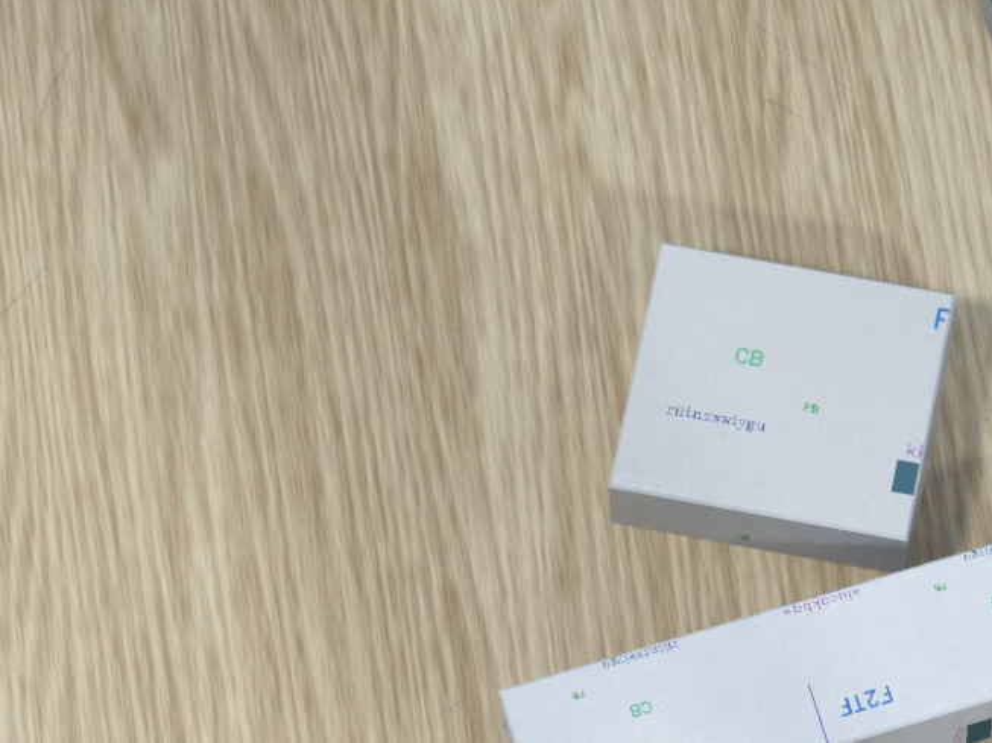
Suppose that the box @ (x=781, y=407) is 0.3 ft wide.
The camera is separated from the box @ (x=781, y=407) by 7 ft.
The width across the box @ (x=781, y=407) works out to 0.3 ft.
